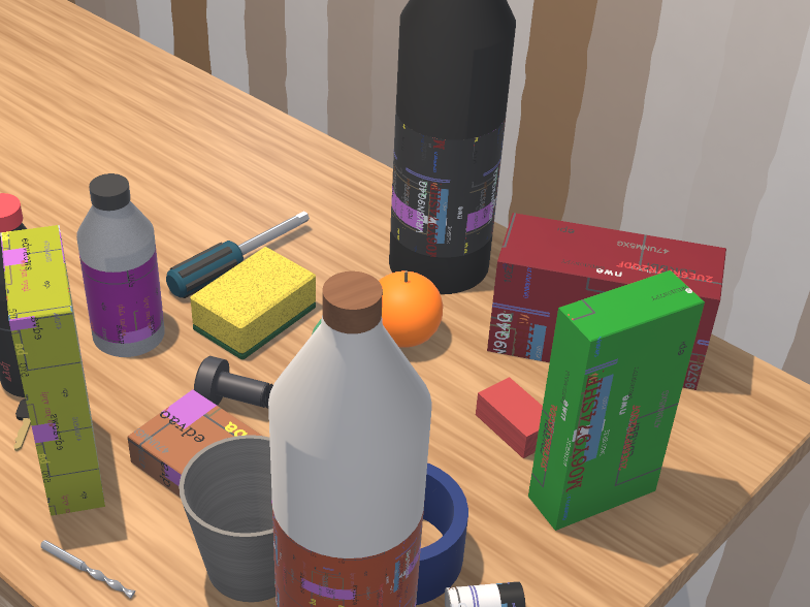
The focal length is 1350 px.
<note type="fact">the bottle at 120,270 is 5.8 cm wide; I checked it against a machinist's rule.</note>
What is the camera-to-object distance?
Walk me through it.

Real span ≈ 5.8 cm (as stated)
Edges: (81, 271), (156, 259)
Apparent span = √((156 − 81)² + (271 − 259)²) = 76 px
Distance = focal length × real span ÷ apparent span = 1350 × 5.8 ÷ 76 = 103.0 cm
